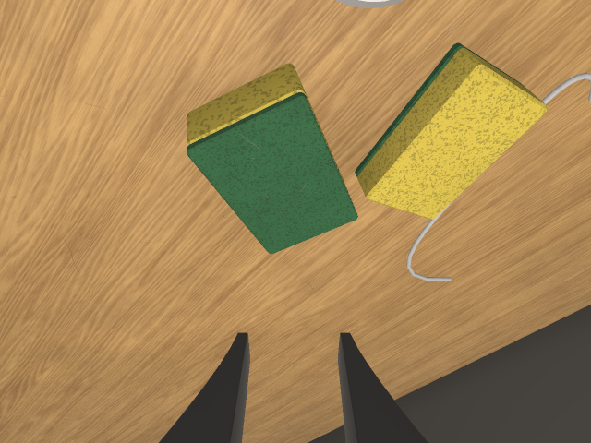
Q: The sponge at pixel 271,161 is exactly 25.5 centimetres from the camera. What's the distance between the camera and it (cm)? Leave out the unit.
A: 25.5
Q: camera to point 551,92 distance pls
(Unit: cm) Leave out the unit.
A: 31.2
